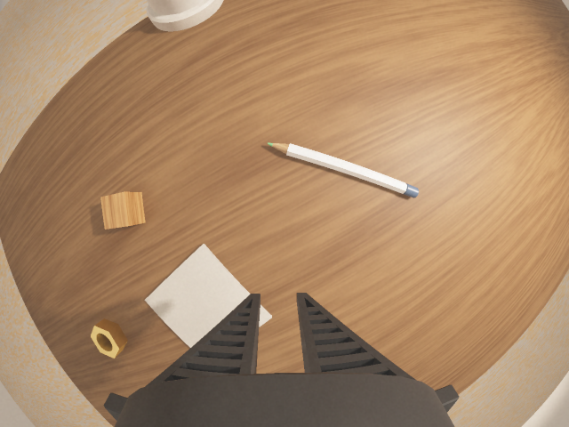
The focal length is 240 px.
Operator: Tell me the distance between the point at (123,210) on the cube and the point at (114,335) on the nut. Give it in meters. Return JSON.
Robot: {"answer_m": 0.145}
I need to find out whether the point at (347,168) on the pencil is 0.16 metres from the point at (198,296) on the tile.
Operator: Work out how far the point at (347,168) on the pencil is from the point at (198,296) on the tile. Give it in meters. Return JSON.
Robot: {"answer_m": 0.174}
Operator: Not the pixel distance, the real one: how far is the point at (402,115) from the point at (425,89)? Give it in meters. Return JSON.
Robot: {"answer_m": 0.049}
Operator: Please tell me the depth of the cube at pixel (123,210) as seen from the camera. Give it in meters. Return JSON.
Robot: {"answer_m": 0.171}
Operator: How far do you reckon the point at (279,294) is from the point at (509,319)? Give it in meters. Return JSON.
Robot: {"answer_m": 0.358}
